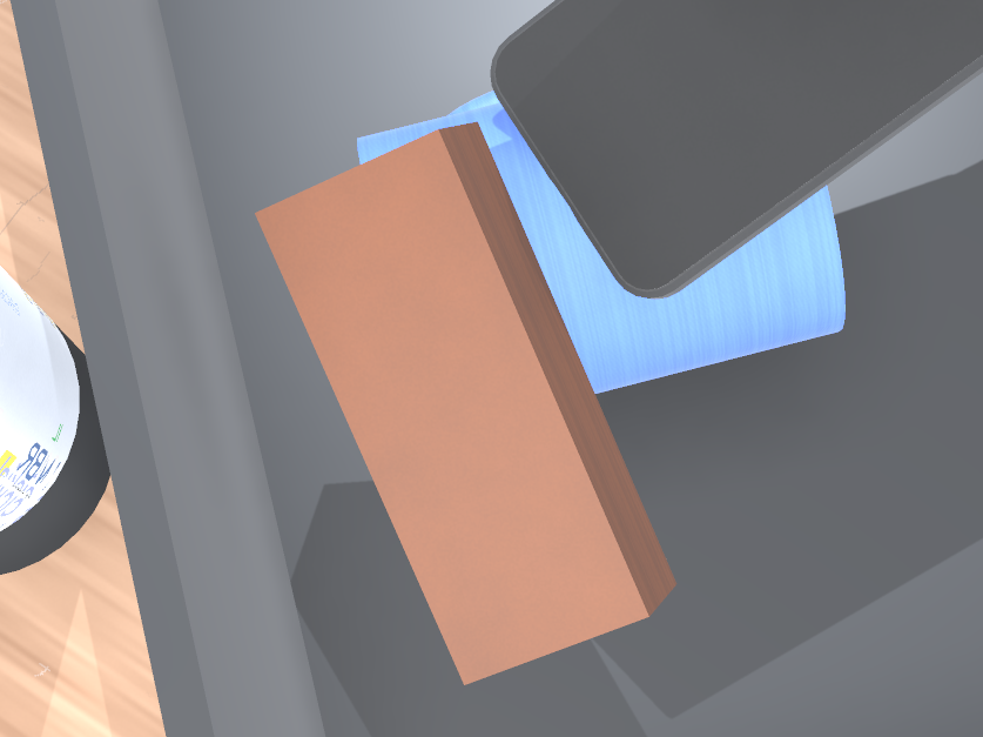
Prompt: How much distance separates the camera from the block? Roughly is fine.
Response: About 20 in from the camera.

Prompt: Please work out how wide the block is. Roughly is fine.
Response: 2 in wide.

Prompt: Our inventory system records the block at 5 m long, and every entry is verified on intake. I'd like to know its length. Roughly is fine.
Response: It looks closer to 5 in, so I'd double-check that 5 m.

